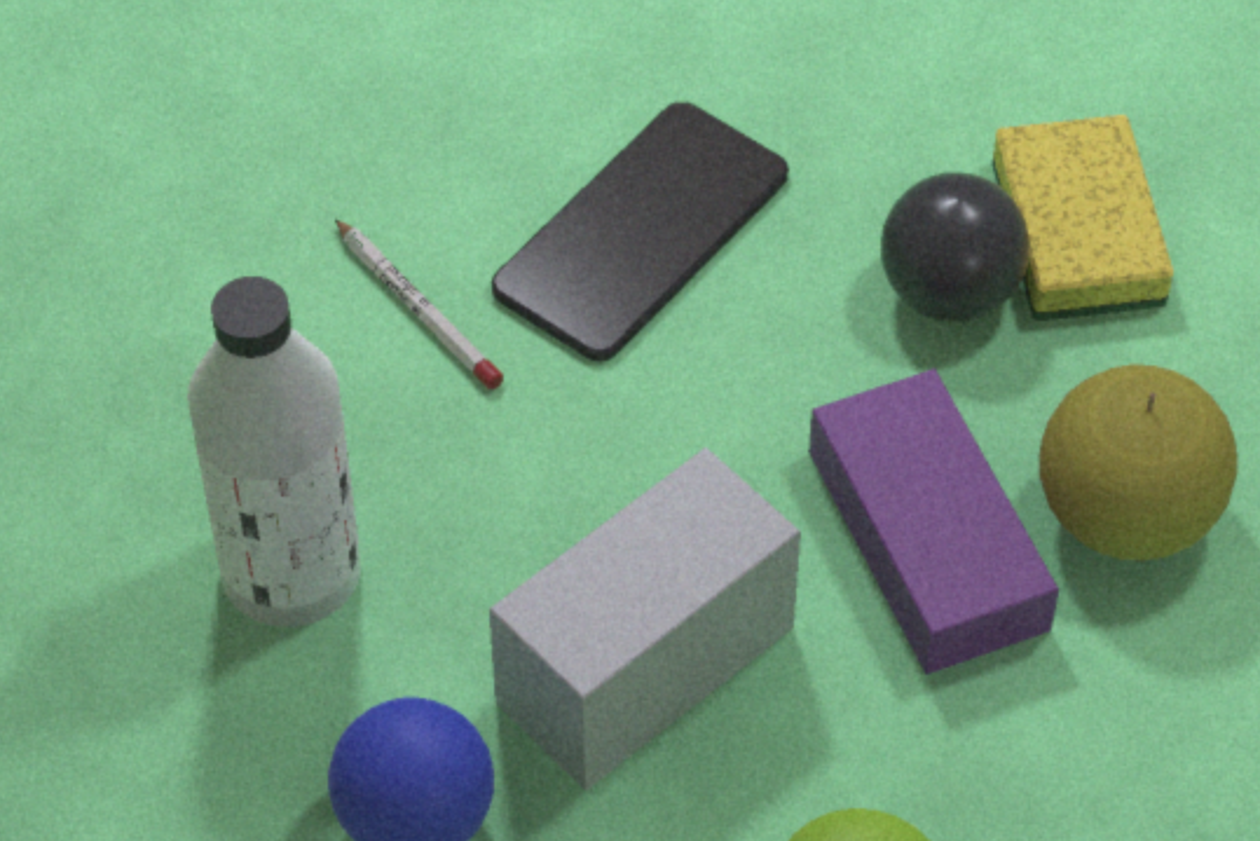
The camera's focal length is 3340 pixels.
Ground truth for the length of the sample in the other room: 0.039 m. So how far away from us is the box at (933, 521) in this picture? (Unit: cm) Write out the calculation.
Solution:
Actual span ≈ 12.9 cm
Edges: (865, 391), (1000, 646)
Span in the image = √((1000 - 865)² + (646 - 391)²) = 289 px
Distance from the camera = focal length · actual span / span in the image = 3340 · 12.9 / 289 = 149.1 cm
